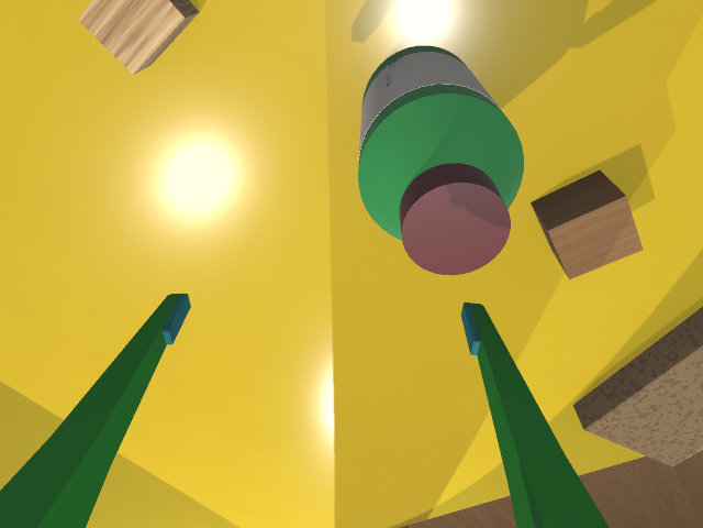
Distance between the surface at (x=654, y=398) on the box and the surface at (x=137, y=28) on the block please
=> about 366 mm
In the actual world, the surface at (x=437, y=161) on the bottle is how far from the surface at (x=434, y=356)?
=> about 215 mm
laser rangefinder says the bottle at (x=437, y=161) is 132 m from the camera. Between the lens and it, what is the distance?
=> About 132 mm, going by the photo. Is 132 m a typo?
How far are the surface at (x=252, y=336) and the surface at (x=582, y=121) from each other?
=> about 238 mm
